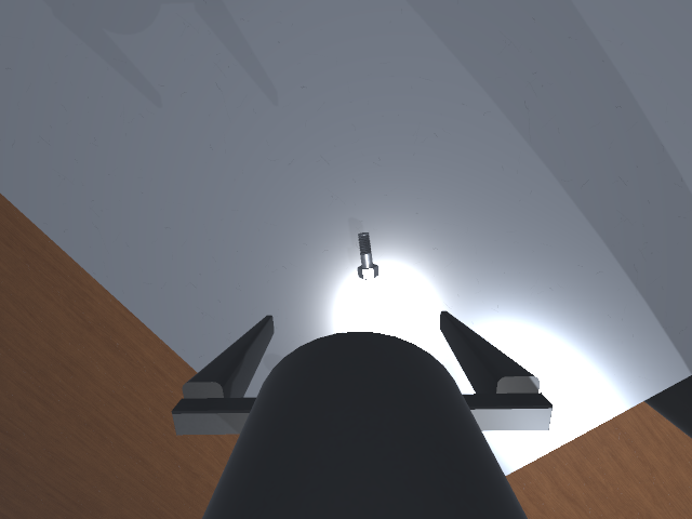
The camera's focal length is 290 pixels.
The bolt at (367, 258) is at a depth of 24.3 centimetres.
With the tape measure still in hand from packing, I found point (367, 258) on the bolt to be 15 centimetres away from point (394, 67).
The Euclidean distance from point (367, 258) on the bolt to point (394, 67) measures 15 centimetres.
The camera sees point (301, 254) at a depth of 26.6 centimetres.
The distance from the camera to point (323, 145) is 24.1 centimetres.
